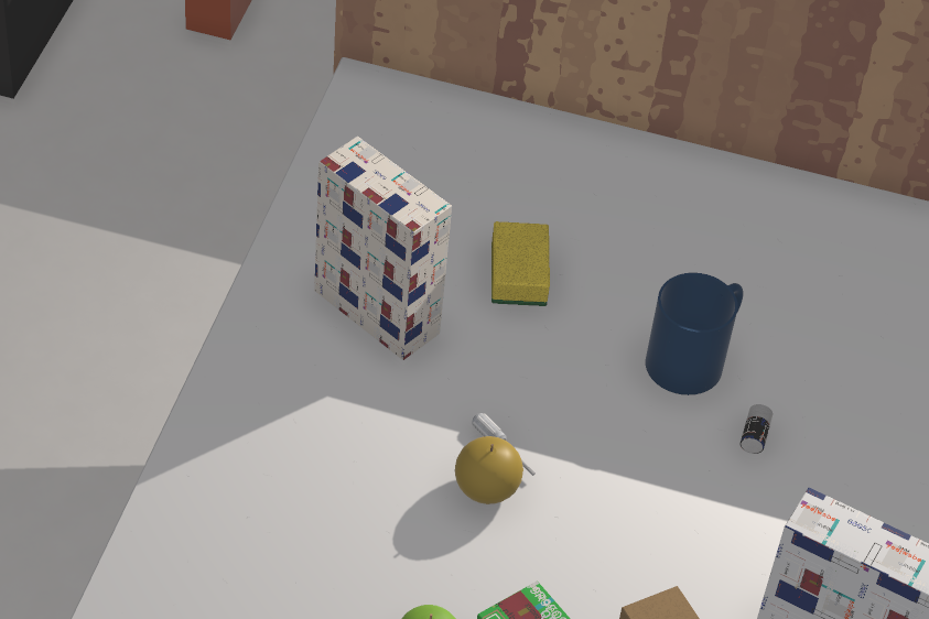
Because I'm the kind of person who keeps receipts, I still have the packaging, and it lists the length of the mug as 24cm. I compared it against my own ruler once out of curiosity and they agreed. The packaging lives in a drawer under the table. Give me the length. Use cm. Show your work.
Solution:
True span ≈ 24.0 cm, as given
There's nothing to calculate: the length is 24.0 cm.
